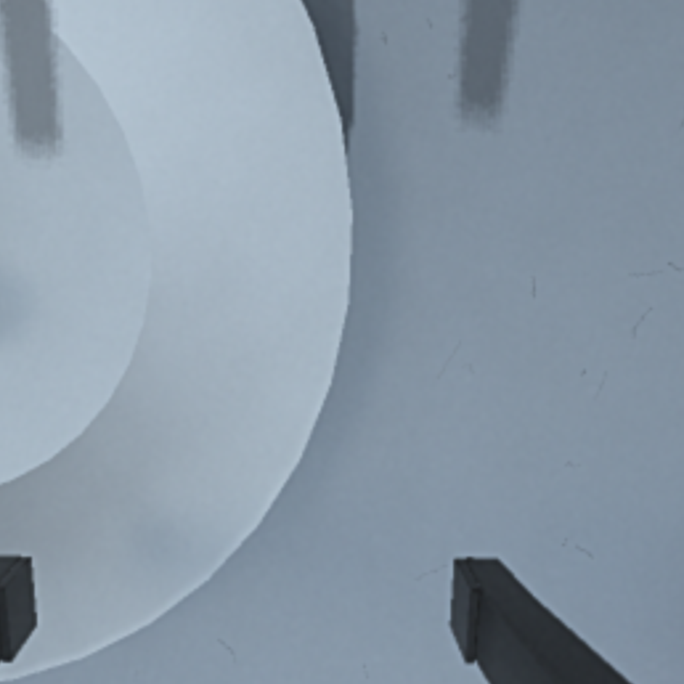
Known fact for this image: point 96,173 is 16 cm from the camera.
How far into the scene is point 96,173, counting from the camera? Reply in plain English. That's 16 cm.
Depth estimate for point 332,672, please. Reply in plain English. Depth: 17.7 cm.
